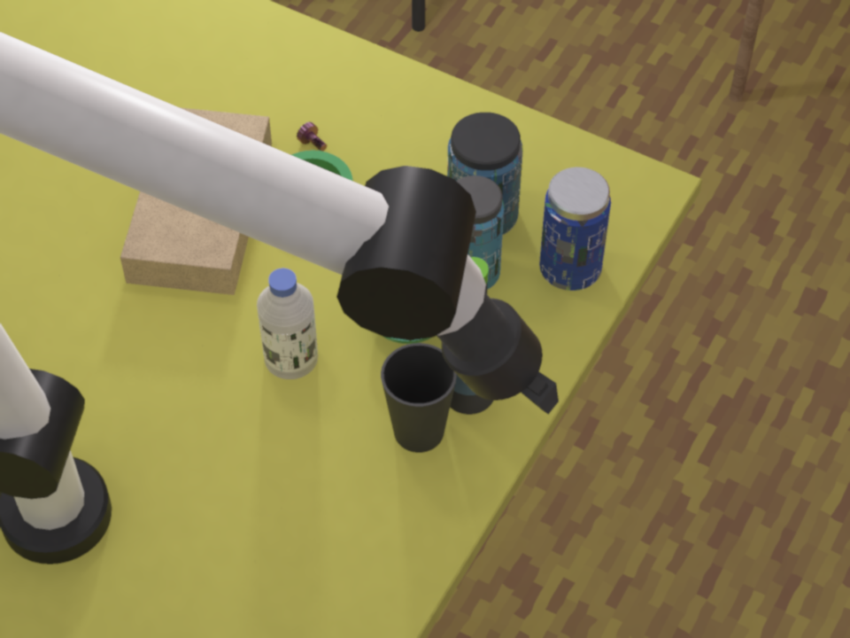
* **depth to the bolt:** 2.1 m.
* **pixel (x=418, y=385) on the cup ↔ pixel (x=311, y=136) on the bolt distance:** 0.4 m.
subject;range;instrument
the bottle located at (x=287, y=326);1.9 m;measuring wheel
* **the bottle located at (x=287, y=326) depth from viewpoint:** 1.9 m.
